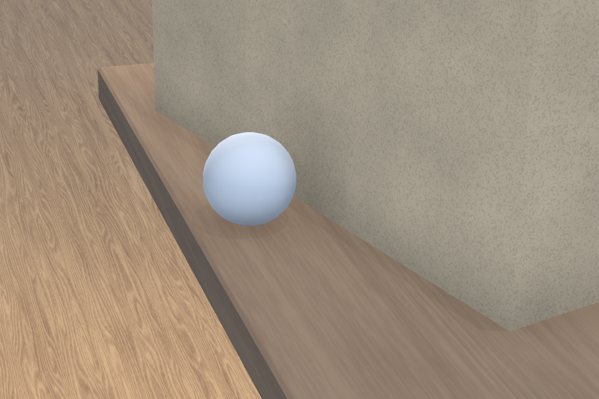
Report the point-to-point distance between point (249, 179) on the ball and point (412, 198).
99 millimeters
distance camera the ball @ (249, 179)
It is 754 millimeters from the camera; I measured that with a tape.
754 millimeters
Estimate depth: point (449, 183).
693 millimeters
